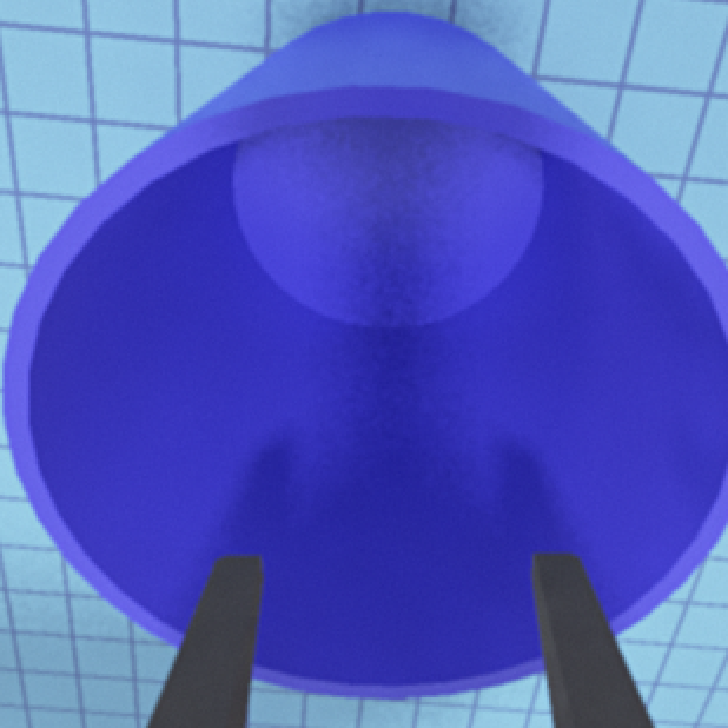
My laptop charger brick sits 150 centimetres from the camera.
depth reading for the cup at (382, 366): 19.7 centimetres
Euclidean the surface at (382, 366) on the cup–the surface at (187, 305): 4.5 centimetres
